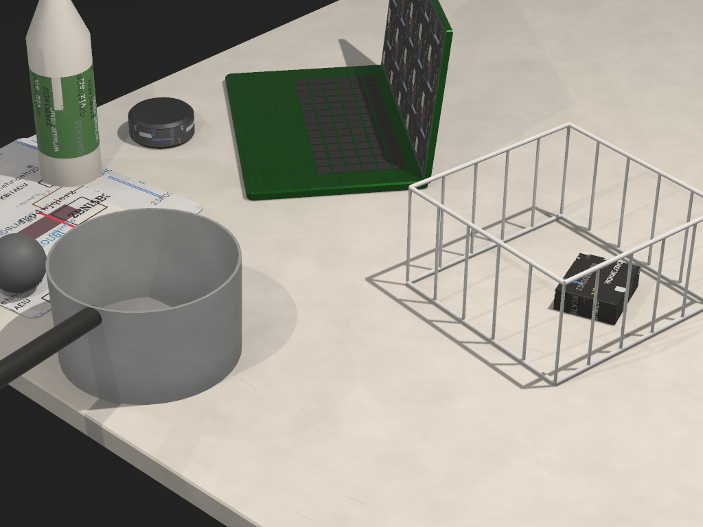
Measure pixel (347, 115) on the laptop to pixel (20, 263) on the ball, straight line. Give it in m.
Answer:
0.55 m.
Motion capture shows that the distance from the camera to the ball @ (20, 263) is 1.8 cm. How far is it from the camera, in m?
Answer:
That 1.8 cm doesn't fit this picture. I'd estimate 1.8 m.
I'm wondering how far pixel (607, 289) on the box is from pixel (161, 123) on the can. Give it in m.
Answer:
0.64 m.
